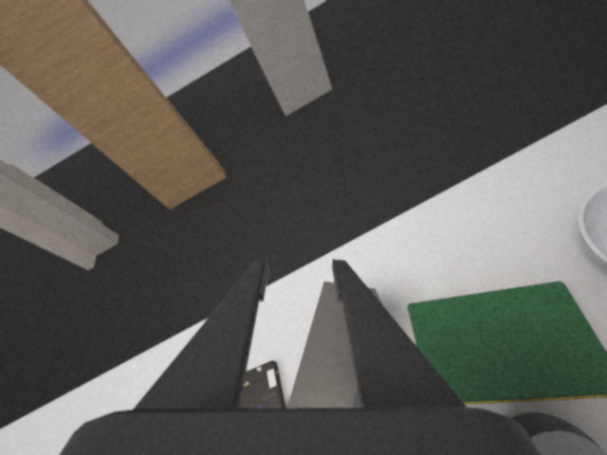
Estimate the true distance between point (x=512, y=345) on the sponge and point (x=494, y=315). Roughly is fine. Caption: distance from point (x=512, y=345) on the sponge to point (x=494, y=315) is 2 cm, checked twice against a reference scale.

2 cm.

